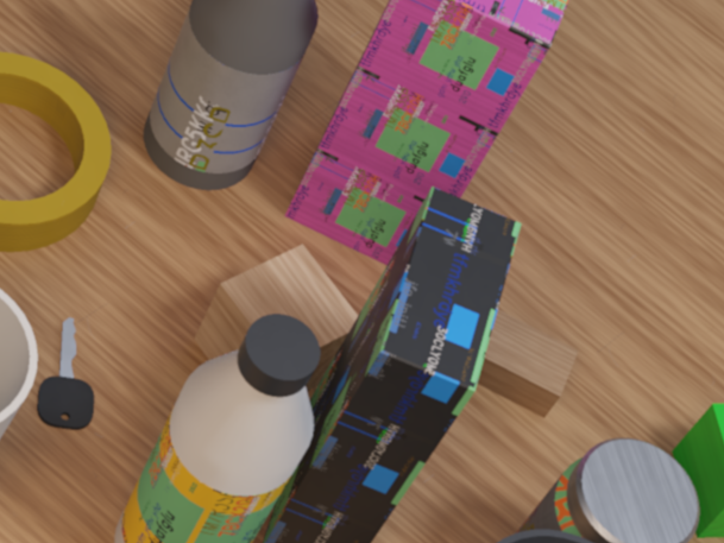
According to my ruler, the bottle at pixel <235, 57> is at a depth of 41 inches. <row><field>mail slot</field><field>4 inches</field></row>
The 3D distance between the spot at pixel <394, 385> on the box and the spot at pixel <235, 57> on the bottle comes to 9 inches.
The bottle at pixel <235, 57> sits 41 inches from the camera.
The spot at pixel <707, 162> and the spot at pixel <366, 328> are 14 inches apart.
